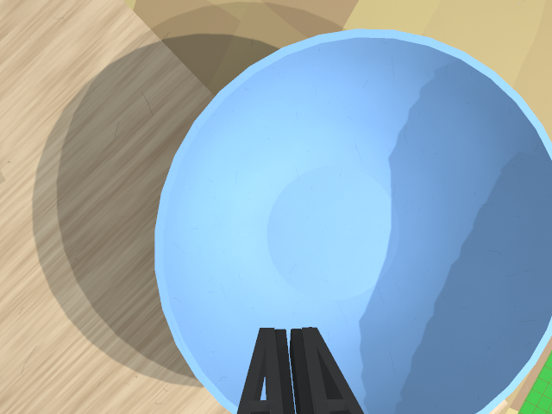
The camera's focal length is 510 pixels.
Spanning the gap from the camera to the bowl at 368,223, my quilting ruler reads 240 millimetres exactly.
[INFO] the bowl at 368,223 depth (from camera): 240 millimetres
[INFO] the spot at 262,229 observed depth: 232 millimetres
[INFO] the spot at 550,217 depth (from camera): 204 millimetres
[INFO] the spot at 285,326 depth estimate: 230 millimetres
